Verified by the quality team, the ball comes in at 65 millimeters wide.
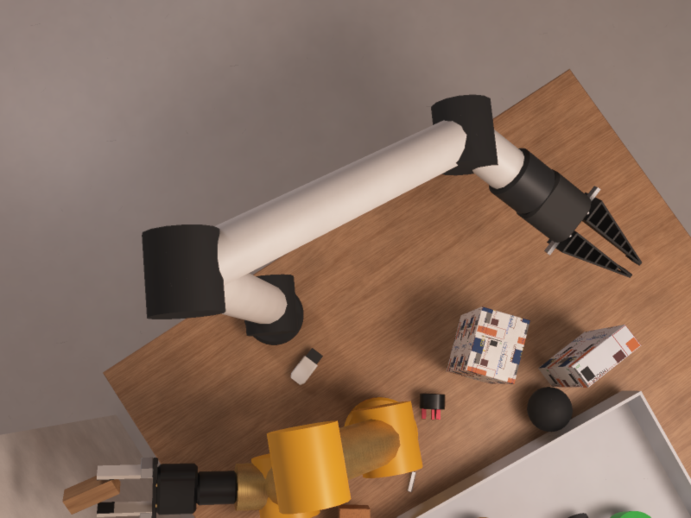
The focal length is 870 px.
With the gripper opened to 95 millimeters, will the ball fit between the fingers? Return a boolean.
true
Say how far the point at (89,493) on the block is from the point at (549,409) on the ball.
660 millimeters
